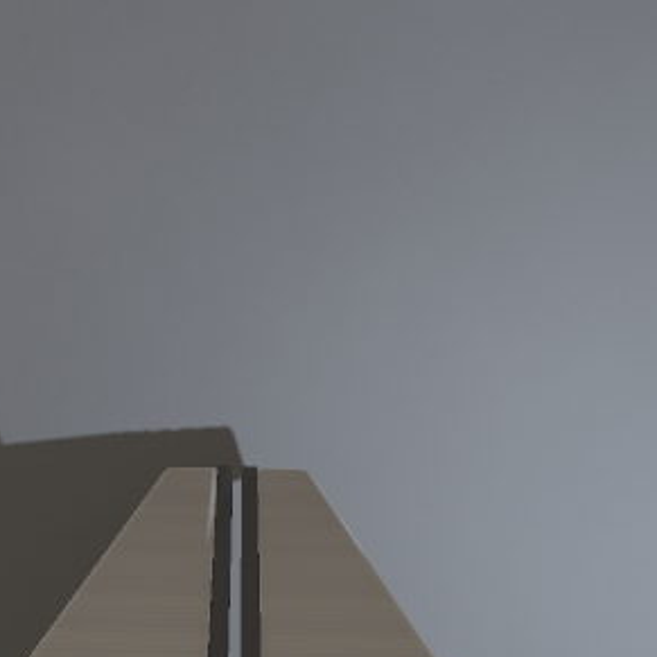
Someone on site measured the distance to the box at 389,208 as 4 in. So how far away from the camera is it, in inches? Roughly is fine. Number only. 4
